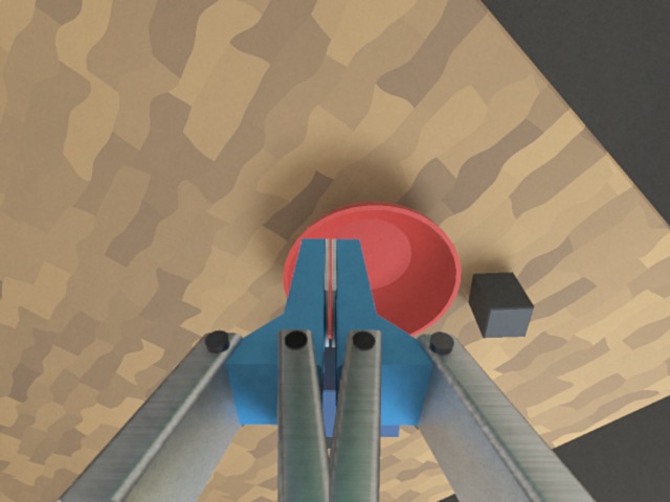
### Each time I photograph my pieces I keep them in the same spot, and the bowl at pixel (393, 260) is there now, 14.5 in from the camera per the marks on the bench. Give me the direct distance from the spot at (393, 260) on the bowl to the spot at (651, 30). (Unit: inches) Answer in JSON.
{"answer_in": 48.6}

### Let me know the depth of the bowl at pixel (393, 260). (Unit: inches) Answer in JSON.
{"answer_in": 14.5}

